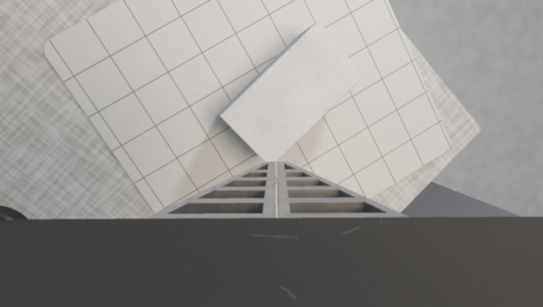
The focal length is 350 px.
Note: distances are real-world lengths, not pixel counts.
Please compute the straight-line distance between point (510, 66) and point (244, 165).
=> Approx. 140 centimetres
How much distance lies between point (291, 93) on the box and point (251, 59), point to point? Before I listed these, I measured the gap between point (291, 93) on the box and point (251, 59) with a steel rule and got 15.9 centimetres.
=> 15.9 centimetres
